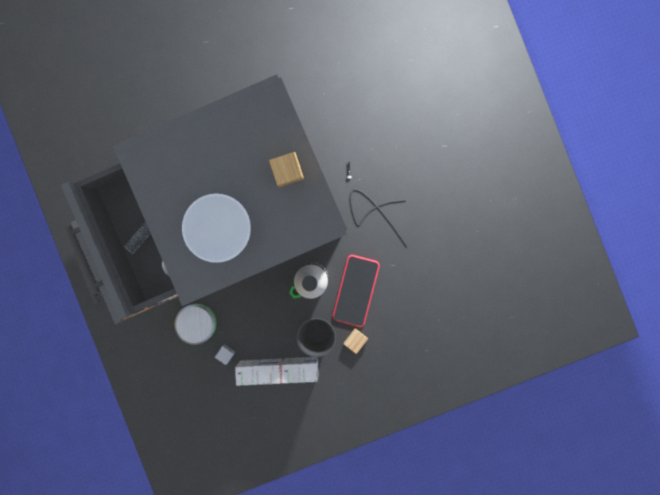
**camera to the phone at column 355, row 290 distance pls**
165.4 centimeters.

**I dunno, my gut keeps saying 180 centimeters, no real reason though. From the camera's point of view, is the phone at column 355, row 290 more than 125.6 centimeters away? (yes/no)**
Yes.

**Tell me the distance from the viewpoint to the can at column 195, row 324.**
163 centimeters.

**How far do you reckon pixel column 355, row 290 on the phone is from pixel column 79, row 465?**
141.1 centimeters.

